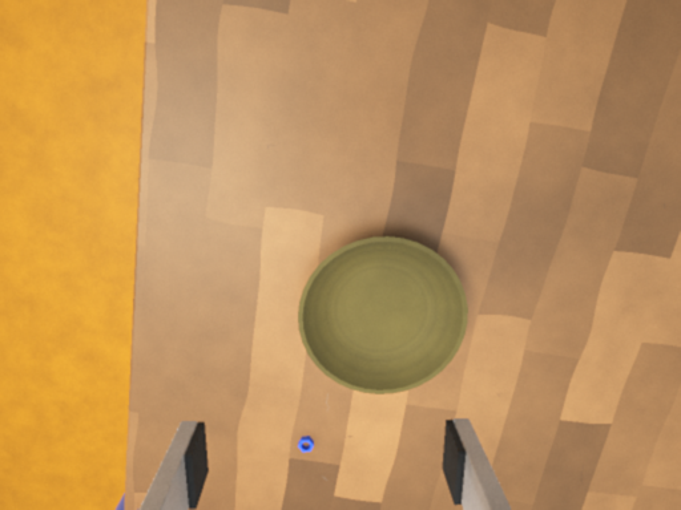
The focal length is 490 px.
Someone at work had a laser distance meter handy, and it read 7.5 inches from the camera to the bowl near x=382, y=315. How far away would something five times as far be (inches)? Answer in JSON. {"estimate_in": 37.5}
